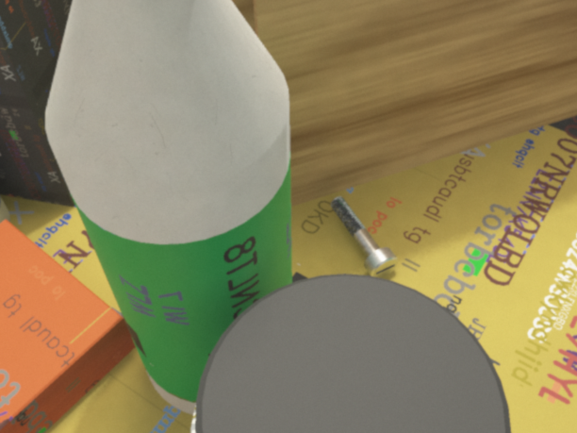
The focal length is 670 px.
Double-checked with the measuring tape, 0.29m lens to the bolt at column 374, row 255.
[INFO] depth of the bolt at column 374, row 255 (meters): 0.29
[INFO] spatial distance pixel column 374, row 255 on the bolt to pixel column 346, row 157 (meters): 0.05
